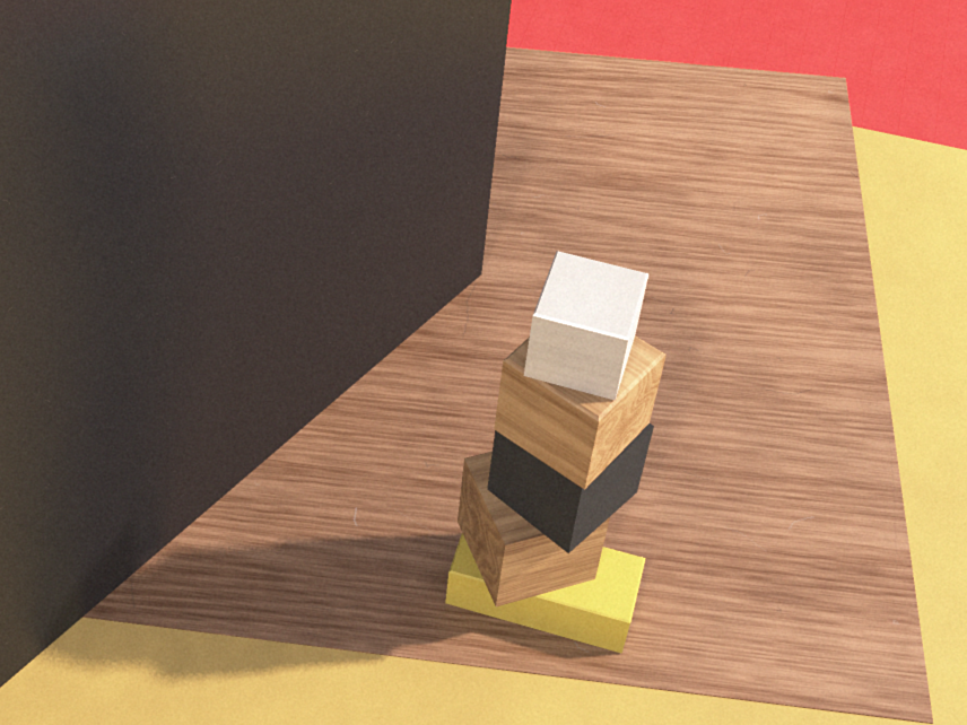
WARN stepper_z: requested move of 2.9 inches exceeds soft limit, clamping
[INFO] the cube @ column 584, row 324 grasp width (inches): 1
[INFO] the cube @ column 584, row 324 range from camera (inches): 15.7
